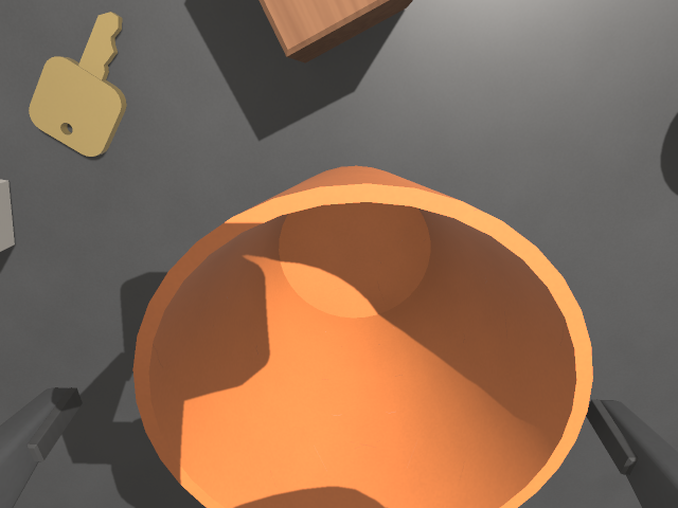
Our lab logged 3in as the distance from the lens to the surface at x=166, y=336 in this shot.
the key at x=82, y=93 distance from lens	5in
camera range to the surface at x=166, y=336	3in
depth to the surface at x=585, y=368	3in
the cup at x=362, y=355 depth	5in
